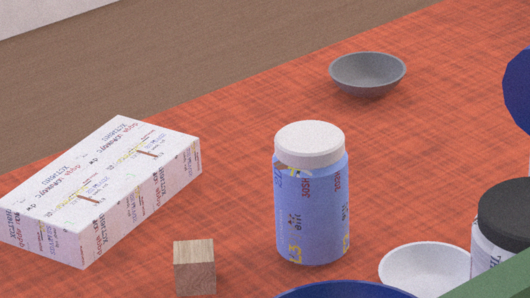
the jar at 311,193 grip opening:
0.059 m.
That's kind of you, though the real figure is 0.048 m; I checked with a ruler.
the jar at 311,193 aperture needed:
0.048 m.
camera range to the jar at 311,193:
0.845 m.
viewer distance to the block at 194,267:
0.85 m.
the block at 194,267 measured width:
0.026 m.
